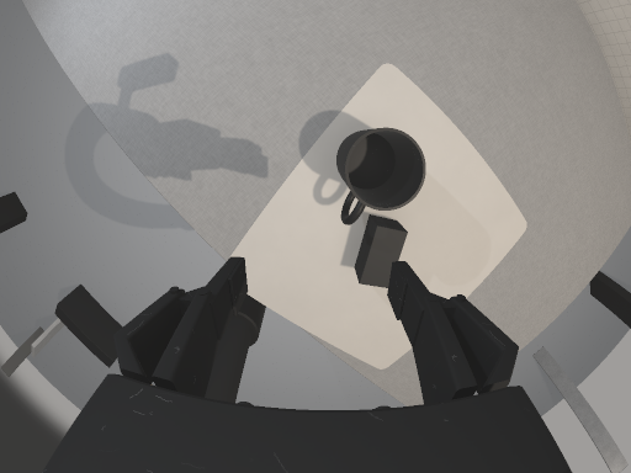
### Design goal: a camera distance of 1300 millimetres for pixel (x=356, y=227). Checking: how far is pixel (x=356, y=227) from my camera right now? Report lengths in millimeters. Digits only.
378

